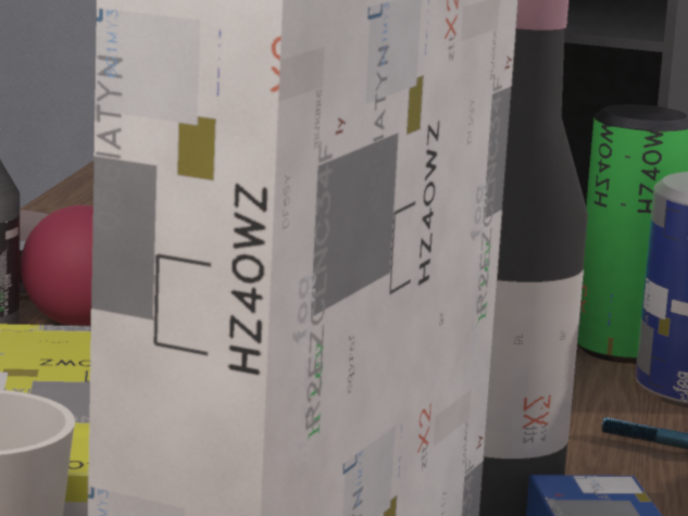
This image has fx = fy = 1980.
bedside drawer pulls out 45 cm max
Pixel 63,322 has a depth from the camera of 107 cm.
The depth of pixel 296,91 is 55 cm.
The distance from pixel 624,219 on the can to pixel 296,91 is 52 cm.
